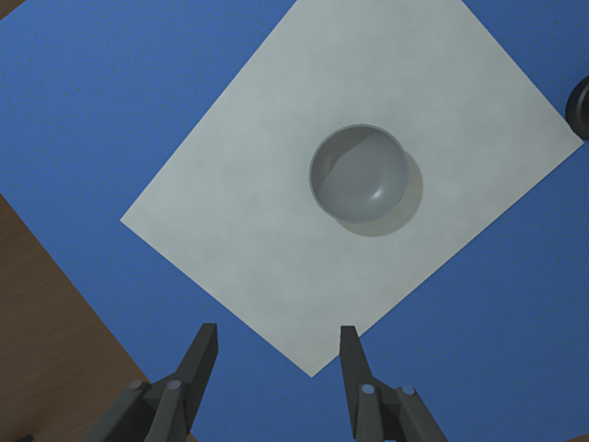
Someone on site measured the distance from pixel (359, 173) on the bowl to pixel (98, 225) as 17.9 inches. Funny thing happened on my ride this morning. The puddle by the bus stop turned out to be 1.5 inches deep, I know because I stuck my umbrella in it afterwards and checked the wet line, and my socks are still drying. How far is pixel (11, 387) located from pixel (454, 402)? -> About 78.4 inches
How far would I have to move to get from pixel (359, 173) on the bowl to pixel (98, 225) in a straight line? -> 17.9 inches
